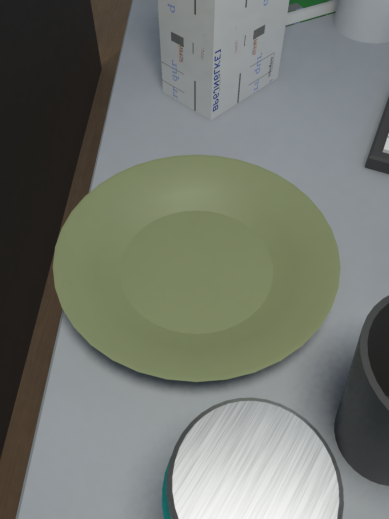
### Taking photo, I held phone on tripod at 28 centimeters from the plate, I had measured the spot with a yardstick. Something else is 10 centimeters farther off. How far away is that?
38 centimeters

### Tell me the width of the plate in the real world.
~16 centimeters

